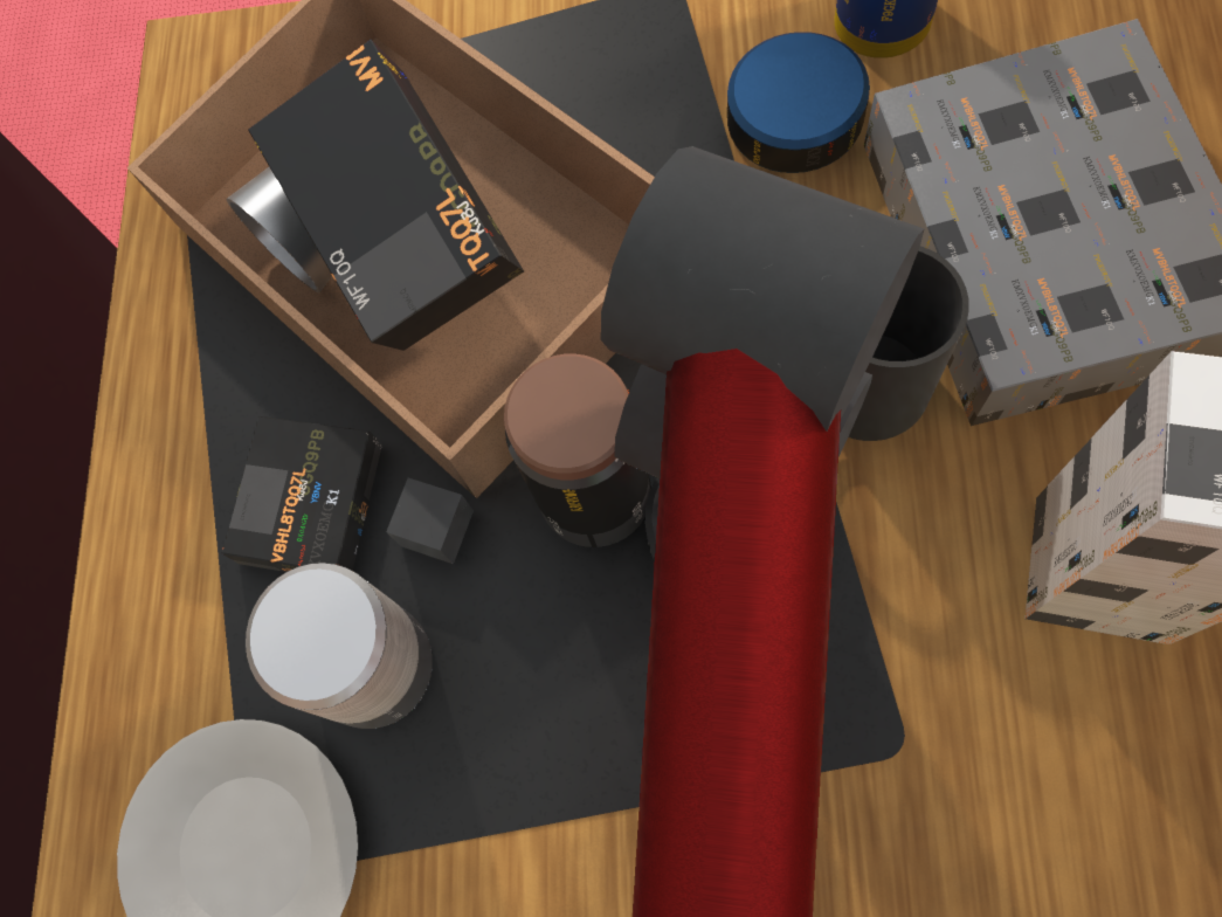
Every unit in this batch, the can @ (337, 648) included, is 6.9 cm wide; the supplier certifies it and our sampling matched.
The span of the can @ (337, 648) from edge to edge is 6.9 cm.
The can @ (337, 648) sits 55.8 cm from the camera.
